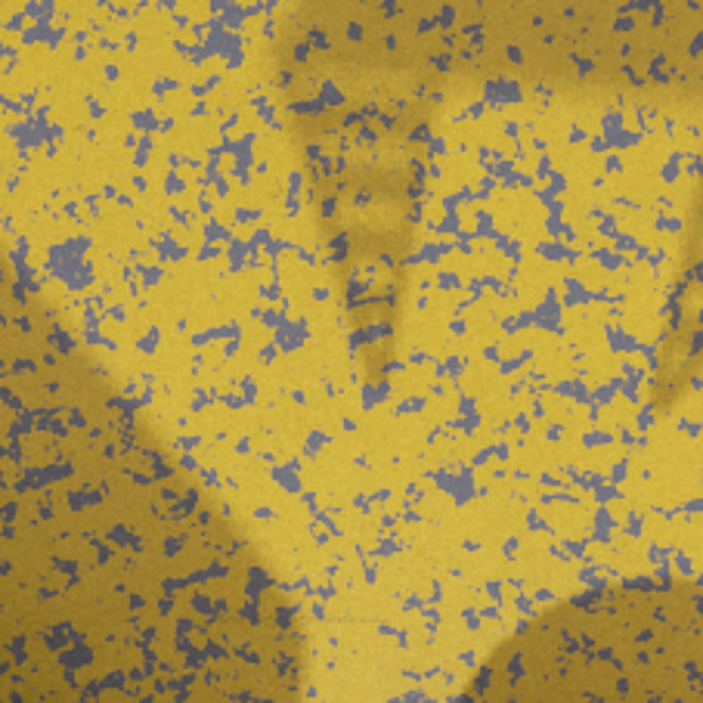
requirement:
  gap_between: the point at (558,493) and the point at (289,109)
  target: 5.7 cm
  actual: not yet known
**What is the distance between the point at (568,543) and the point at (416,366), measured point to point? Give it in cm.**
4.4 cm.

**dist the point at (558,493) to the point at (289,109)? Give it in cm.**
8.8 cm.

